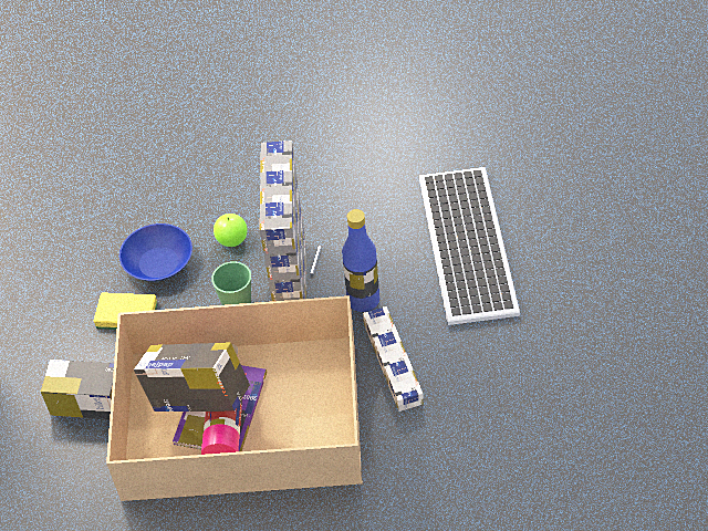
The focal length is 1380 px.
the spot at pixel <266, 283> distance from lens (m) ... 2.55
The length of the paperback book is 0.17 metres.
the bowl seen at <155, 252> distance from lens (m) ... 2.6
